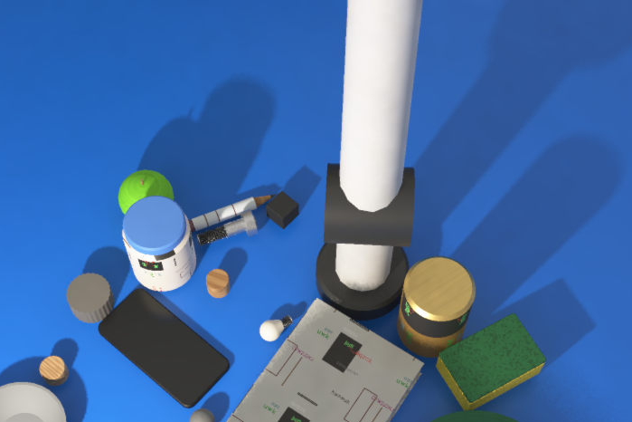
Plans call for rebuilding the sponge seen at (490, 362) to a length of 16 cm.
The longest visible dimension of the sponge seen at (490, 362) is 10.3 cm.
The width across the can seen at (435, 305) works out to 7.1 cm.
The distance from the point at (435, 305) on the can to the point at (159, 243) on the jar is 29.5 cm.
